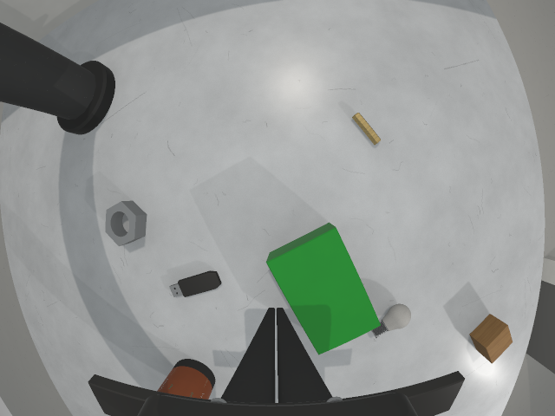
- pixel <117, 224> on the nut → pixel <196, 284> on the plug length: 102 millimeters
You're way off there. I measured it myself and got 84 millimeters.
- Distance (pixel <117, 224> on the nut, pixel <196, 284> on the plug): 84 millimeters
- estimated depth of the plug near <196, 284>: 184 millimeters
